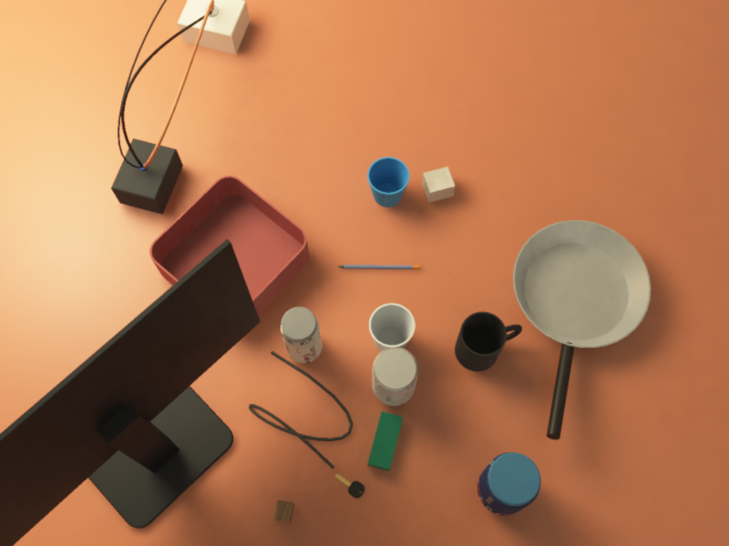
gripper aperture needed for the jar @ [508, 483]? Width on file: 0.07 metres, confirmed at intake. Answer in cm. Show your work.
Physical size ≈ 7.0 cm, as given
No estimate is needed, so the answer is 7.0 cm.
